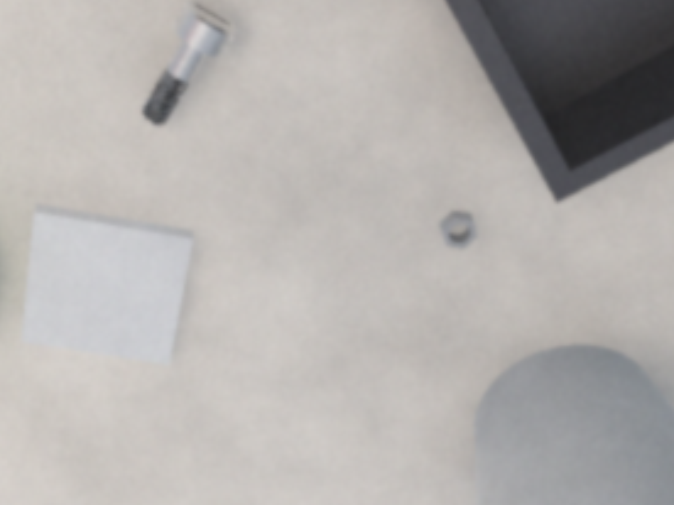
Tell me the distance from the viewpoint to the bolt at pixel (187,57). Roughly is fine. Approximately 31 cm
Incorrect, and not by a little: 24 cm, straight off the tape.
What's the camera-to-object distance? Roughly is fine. 24 cm
